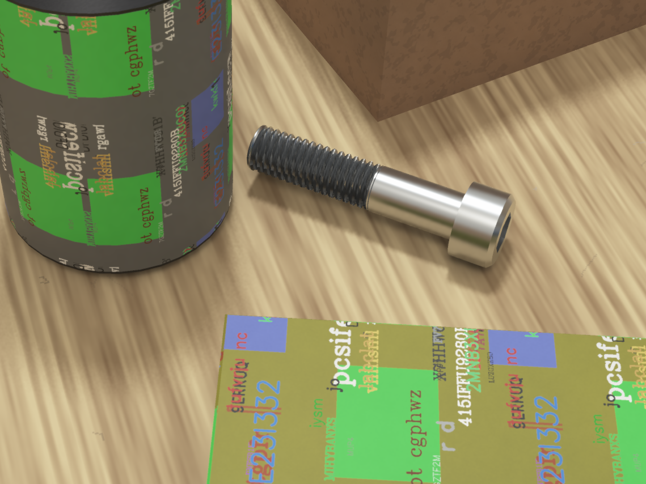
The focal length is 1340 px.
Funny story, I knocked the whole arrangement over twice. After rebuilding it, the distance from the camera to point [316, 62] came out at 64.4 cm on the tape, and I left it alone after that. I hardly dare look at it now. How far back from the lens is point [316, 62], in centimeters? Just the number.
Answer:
64.4
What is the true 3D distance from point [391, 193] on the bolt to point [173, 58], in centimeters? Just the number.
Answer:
12.4
